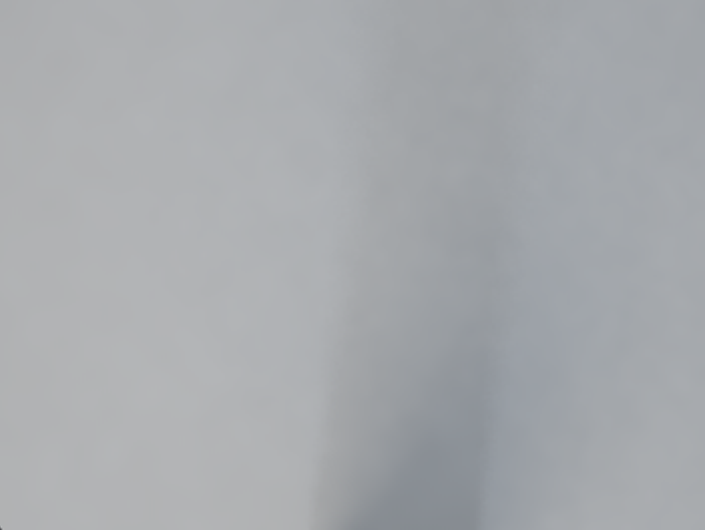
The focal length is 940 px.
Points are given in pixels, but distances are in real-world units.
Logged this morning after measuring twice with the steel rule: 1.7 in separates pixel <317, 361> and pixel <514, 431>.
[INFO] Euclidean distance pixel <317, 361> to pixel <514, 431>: 1.7 in
